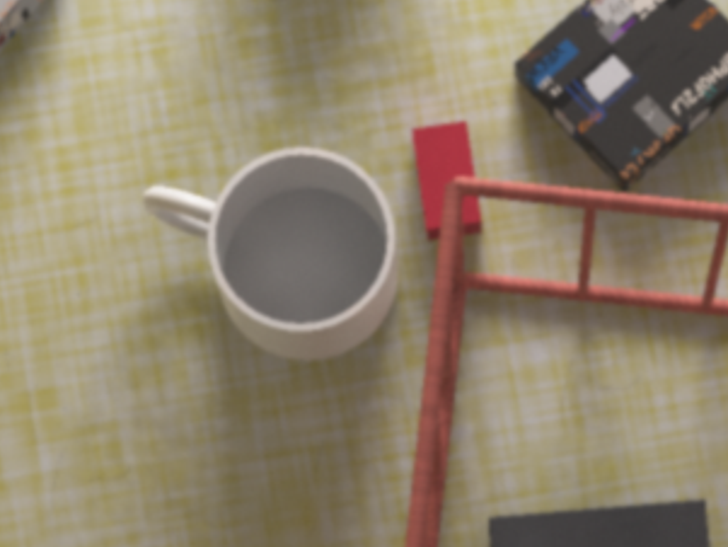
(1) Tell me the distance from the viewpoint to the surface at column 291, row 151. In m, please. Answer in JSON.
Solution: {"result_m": 2.09}
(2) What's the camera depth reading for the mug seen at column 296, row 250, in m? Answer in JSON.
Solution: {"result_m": 2.15}
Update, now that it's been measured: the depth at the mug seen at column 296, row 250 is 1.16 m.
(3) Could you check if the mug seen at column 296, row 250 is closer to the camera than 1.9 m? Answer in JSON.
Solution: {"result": true}
